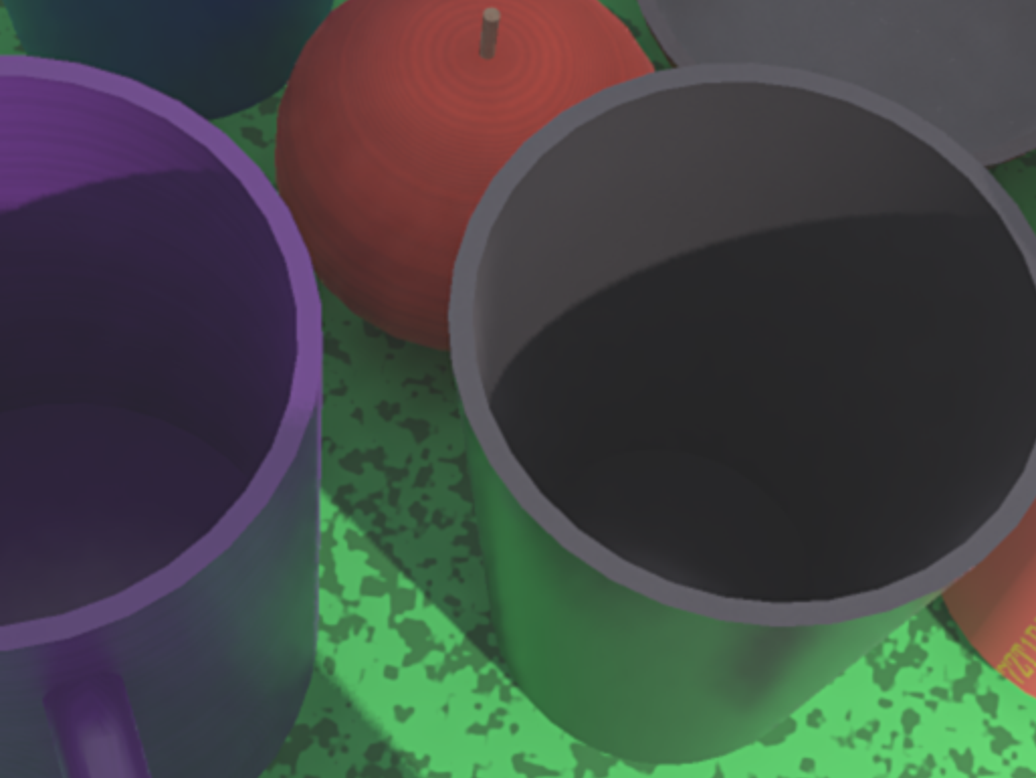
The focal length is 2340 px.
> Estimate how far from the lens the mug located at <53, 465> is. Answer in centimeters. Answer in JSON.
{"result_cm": 38}
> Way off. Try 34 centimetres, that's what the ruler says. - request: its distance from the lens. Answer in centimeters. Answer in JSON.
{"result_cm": 34}
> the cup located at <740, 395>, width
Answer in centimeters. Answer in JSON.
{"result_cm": 8}
